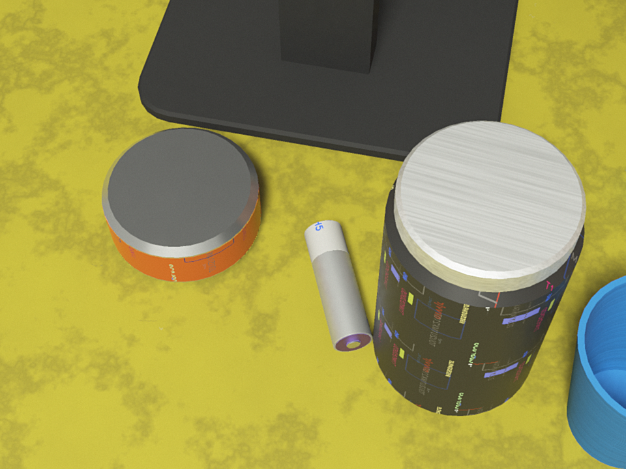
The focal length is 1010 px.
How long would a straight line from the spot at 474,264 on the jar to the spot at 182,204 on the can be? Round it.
I'd say 8 in.

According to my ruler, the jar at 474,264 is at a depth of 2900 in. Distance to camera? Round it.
That 2900 in doesn't fit this picture. I'd estimate 15 in.

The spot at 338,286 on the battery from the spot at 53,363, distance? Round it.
Looks like 6 in.

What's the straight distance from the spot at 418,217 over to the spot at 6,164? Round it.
About 12 in apart.

